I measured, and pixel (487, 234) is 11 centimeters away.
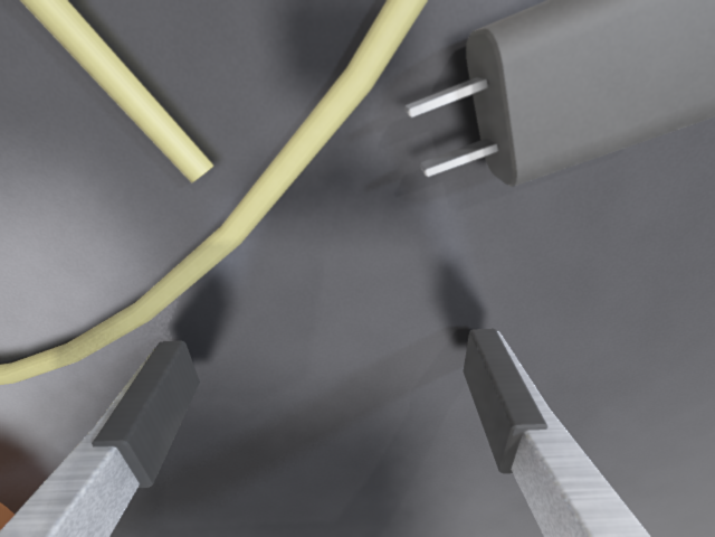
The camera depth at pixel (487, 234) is 11 centimeters.
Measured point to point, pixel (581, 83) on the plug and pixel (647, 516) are 25.1 centimeters apart.
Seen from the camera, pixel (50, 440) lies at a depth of 15.3 centimeters.
